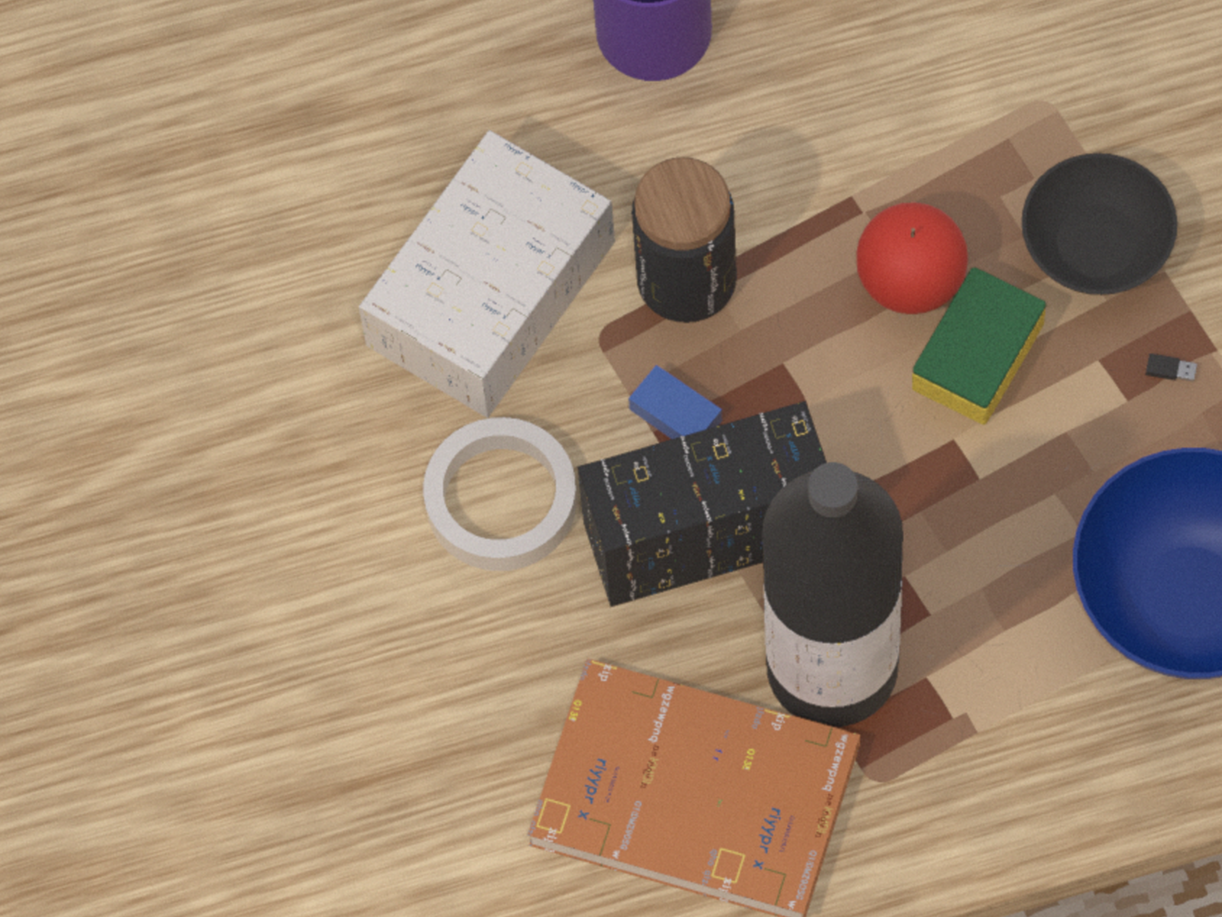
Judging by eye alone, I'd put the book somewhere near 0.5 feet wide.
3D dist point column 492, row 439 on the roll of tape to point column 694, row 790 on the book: 0.9 feet
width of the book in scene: 0.4 feet
